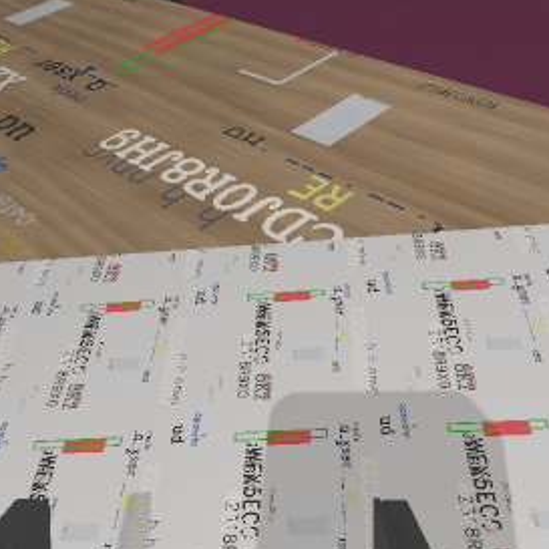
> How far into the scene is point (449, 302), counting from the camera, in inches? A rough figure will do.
Estimated at 8 inches.
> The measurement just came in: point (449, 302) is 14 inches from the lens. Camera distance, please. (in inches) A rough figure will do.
It's 14 inches, as stated.
